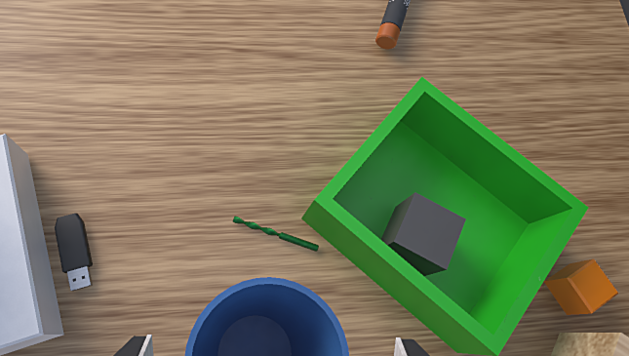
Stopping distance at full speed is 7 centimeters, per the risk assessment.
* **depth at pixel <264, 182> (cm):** 32
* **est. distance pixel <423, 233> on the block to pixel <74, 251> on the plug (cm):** 22
